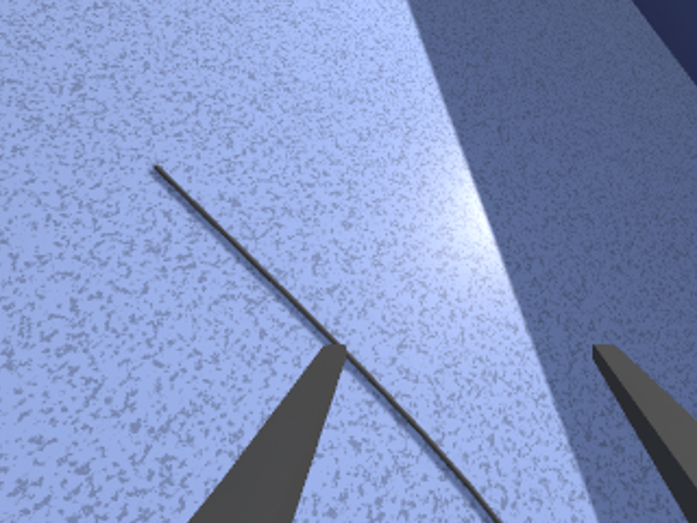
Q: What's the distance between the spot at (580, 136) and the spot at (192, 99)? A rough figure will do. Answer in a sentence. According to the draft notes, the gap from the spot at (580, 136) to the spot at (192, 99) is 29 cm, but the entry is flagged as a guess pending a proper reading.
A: The vector from the spot at (580, 136) to the spot at (192, 99) has a length of 41 cm.
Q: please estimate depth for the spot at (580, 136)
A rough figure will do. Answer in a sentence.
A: The camera is separated from the spot at (580, 136) by 49 cm.
